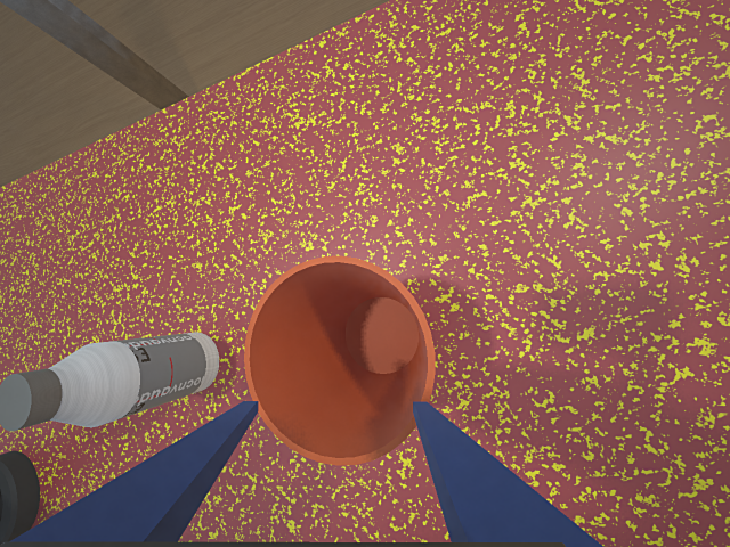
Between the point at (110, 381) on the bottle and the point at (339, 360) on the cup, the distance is 14.4 cm.
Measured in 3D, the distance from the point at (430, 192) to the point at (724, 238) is 17.9 cm.
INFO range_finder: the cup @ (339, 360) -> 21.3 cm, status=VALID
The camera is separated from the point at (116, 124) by 170.2 cm.
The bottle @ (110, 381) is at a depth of 18.5 cm.
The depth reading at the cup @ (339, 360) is 21.3 cm.
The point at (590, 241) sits 19.8 cm from the camera.
